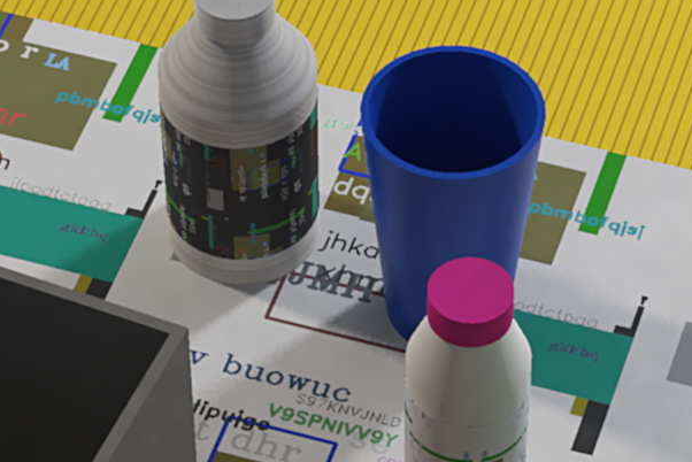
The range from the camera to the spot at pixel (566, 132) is 221.5 centimeters.
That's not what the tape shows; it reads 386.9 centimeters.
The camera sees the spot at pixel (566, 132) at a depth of 386.9 centimeters.
